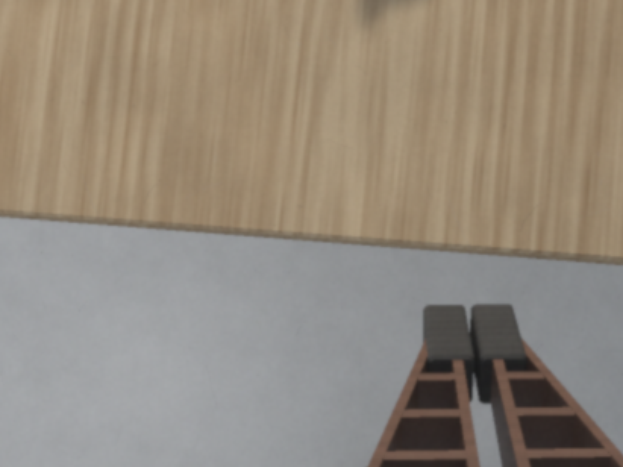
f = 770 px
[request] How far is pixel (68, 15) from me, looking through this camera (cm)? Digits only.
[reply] 47
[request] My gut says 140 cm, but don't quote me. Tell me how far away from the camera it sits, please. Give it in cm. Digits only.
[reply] 47
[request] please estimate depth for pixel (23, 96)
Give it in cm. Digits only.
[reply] 47
